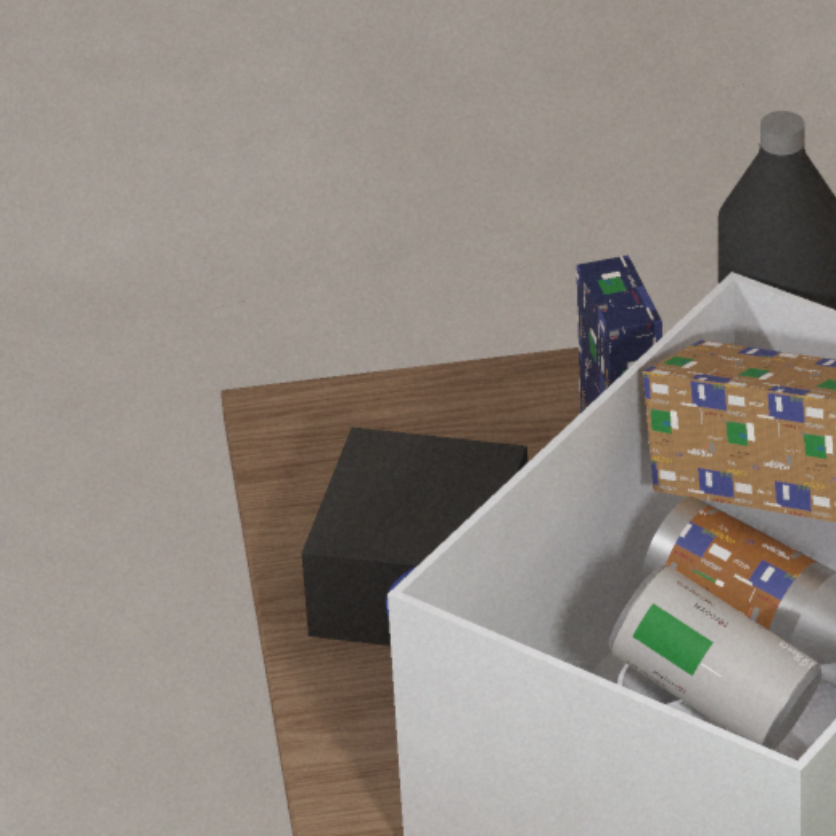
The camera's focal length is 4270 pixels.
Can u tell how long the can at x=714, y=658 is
0.13m
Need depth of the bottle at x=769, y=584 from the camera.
2.75m
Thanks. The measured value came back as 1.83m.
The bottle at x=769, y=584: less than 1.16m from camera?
No
